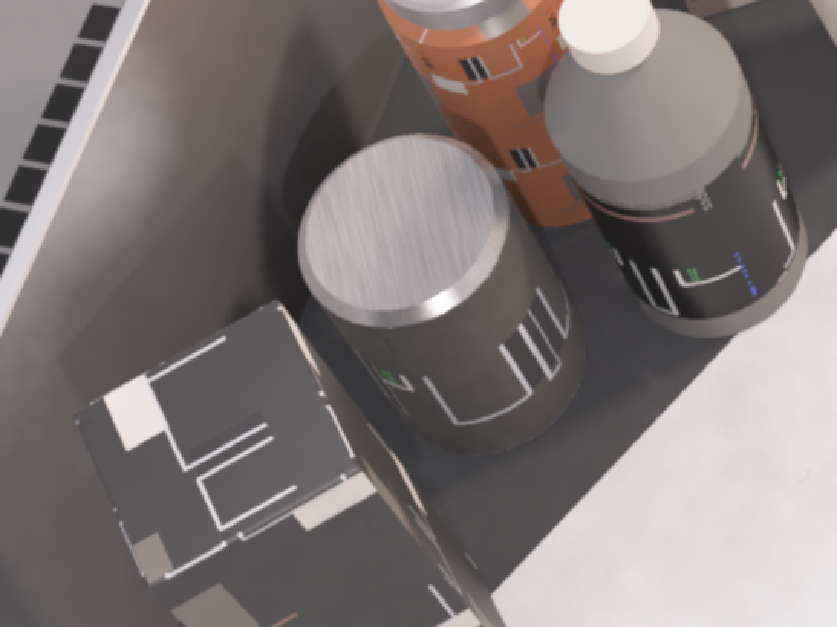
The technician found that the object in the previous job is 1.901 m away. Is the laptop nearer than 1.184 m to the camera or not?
yes
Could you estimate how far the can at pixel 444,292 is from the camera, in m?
0.993 m
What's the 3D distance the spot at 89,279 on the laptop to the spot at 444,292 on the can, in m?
0.117 m
